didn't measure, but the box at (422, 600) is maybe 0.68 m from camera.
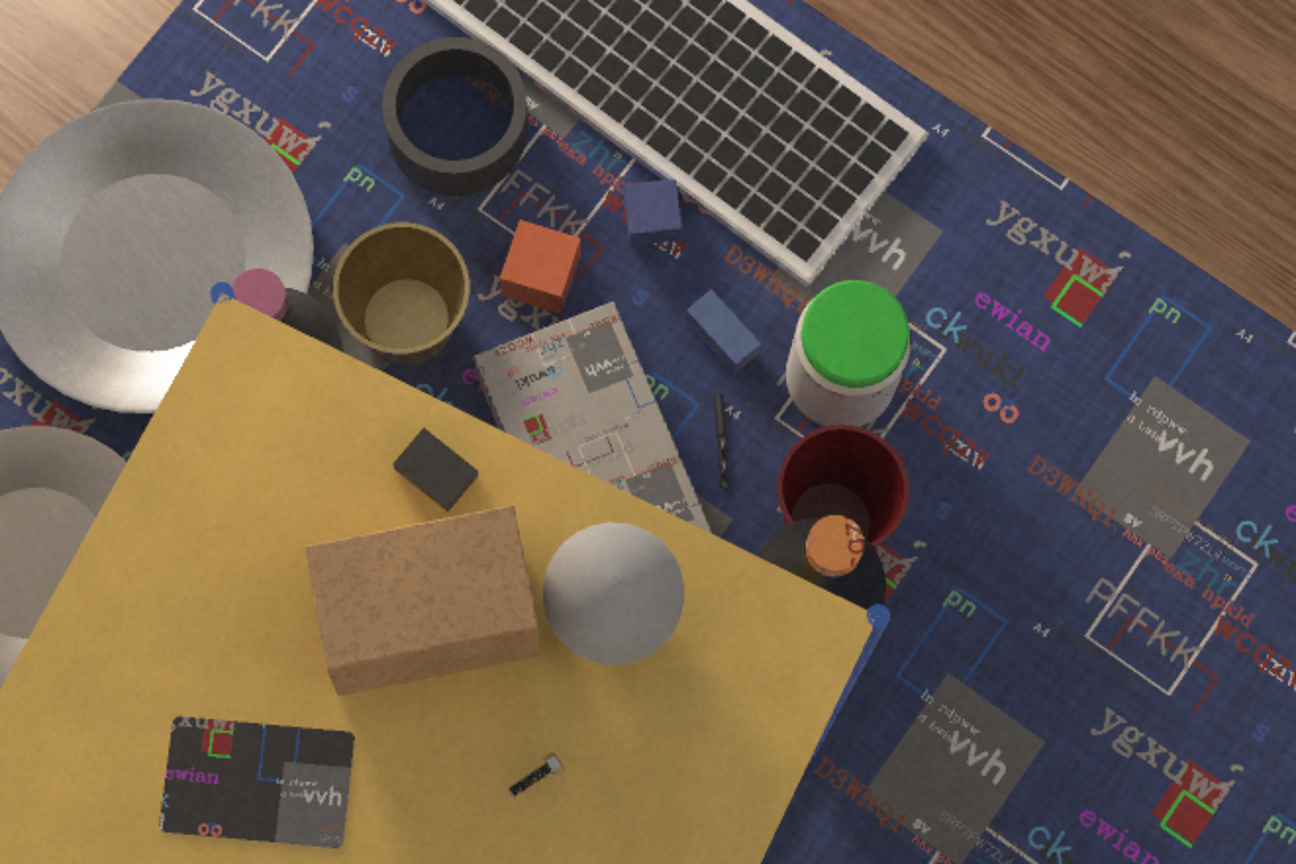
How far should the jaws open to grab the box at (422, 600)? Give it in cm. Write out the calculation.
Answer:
Distance from the camera ≈ 142.6 cm
Edge pixels: (319, 621), (528, 579)
Size in pixels = √((528 - 319)² + (621 - 579)²) = 213 px
Focal length ≈ 3170 px
True size = distance from the camera · size in pixels / focal length = 142.6 · 213 / 3170 = 9.6 cm
